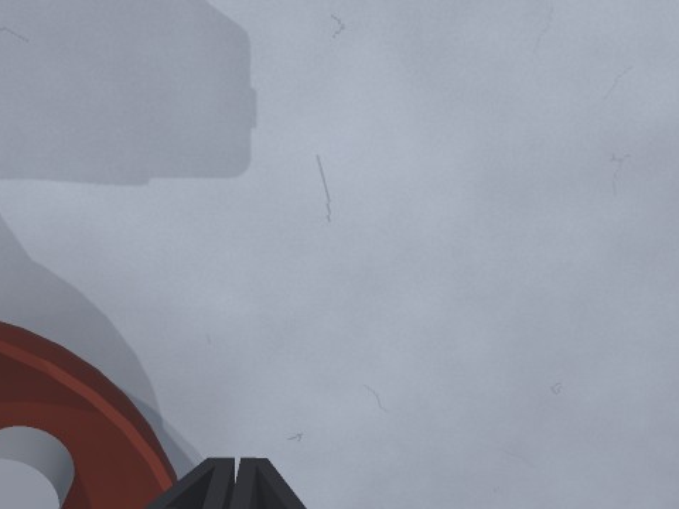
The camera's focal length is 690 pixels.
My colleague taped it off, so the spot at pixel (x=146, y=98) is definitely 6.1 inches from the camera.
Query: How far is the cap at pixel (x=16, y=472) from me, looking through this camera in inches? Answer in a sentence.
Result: That's 6.6 inches.
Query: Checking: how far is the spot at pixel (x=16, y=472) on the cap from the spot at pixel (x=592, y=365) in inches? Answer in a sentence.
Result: I get 5.9 inches.
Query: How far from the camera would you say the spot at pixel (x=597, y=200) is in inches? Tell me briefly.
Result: 6.8 inches.
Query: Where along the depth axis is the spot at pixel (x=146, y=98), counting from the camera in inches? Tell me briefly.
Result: 6.1 inches.
